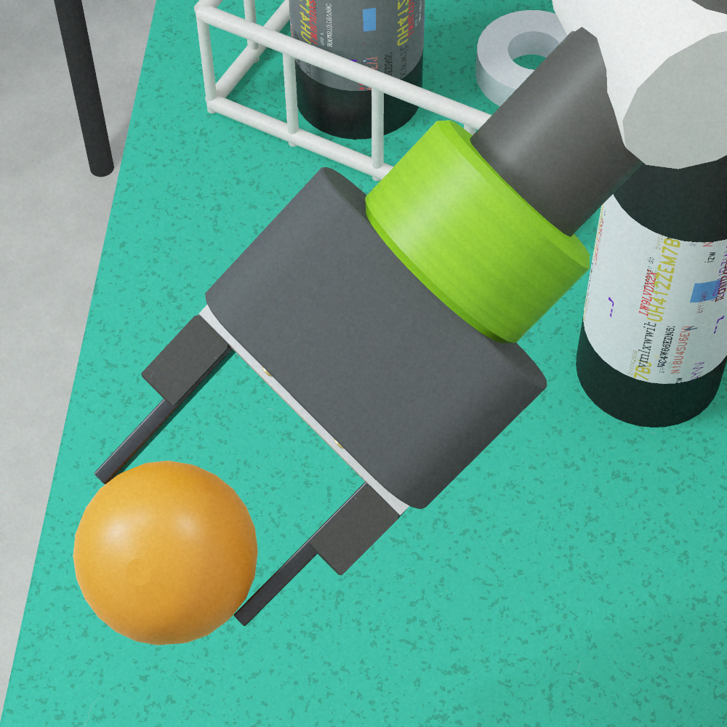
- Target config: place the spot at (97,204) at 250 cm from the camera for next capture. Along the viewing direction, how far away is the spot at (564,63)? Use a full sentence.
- In camera coordinates, the spot at (564,63) has a depth of 52.3 cm.
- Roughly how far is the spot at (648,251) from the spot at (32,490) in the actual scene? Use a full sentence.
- The segment joining the spot at (648,251) and the spot at (32,490) has a length of 106.2 cm.
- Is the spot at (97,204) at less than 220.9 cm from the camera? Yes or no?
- Yes
